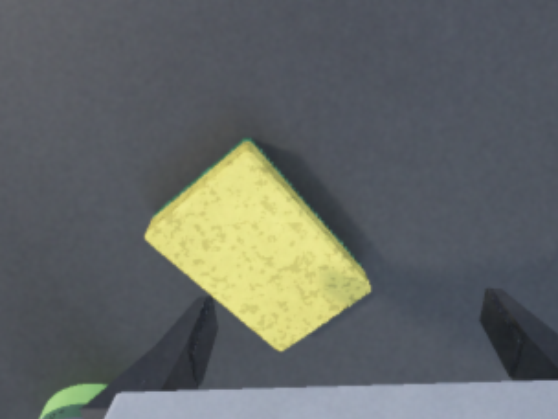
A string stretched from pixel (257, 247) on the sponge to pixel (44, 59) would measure 12cm.
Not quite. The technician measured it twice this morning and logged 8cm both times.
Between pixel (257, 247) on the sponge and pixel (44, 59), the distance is 8cm.
